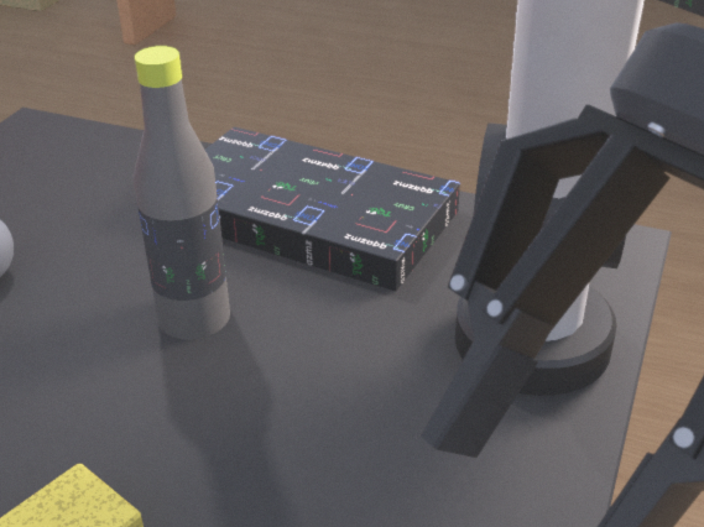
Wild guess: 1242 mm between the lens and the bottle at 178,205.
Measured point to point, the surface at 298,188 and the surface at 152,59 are 263 mm apart.
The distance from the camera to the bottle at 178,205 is 674 mm.
